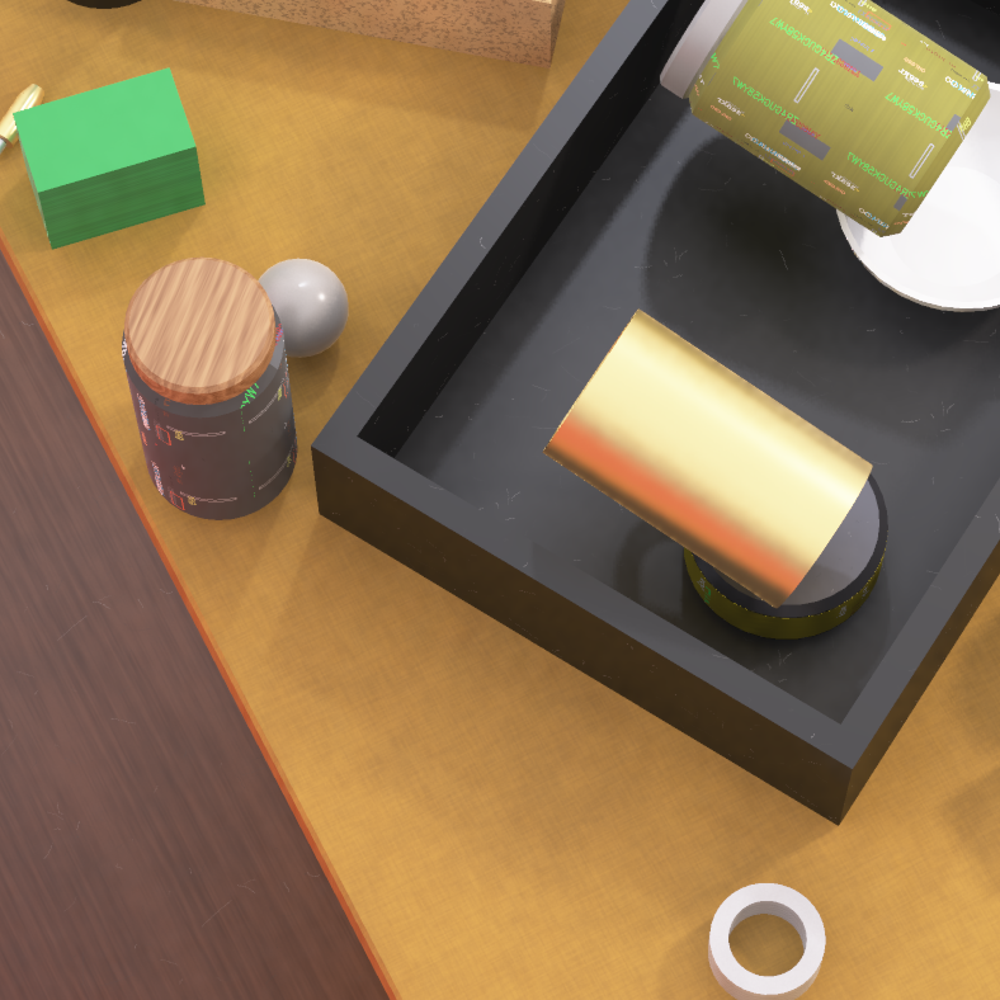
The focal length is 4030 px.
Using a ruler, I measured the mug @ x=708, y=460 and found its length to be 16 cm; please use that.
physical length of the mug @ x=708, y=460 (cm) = 16
